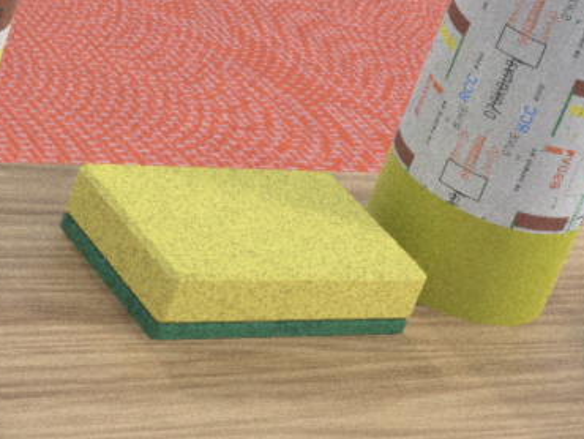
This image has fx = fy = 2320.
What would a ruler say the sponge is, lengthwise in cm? 11.5
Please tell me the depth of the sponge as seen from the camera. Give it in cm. 75.7
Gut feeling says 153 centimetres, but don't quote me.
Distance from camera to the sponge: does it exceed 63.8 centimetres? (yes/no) yes
